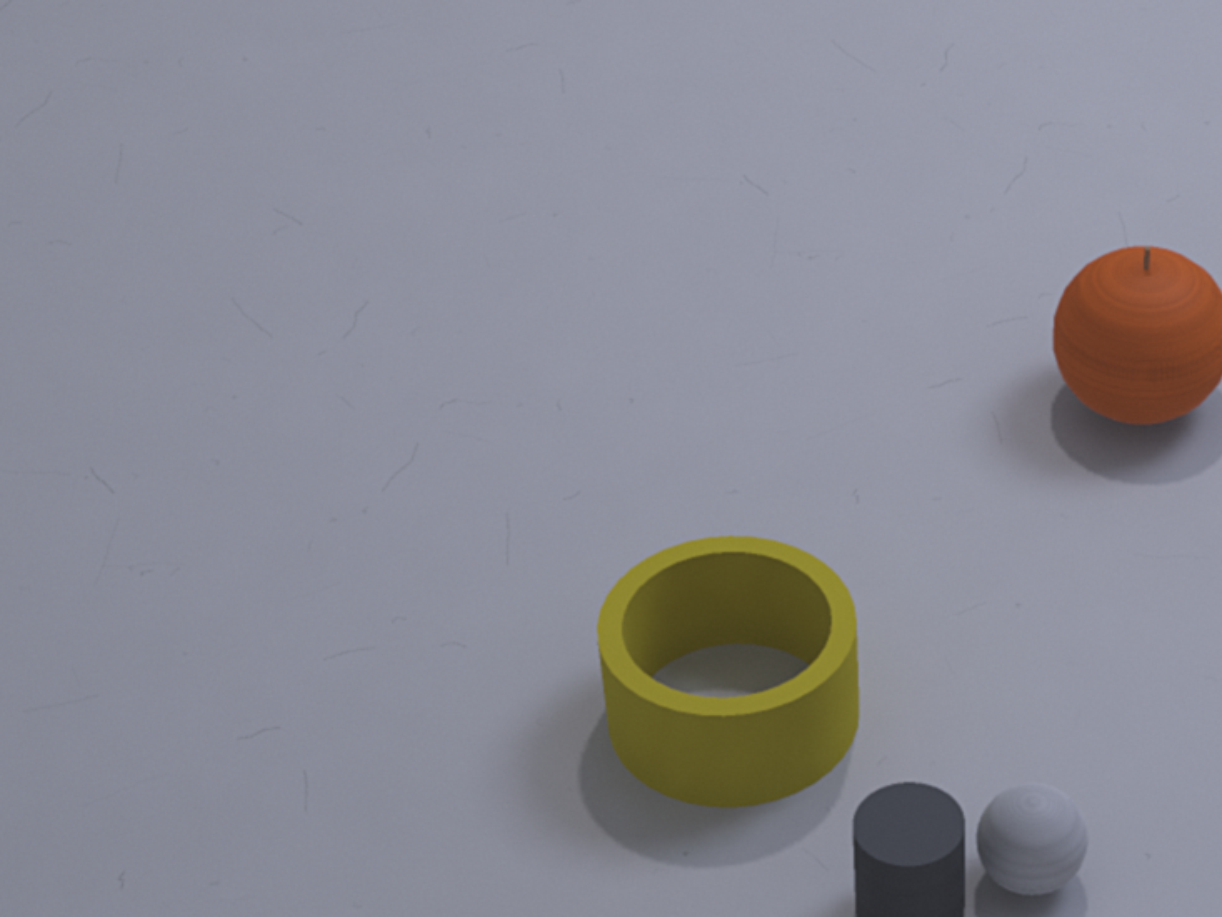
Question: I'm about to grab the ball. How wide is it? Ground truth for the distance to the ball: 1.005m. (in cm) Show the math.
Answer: Distance from the camera ≈ 100.5 cm (as stated)
Opposite edges: (977, 839), (1087, 839)
Size in the image = 1087 - 977 = 110 px
Focal length ≈ 2900 px
True size = distance from the camera × size in the image / focal length = 100.5 × 110 / 2900 = 3.8 cm
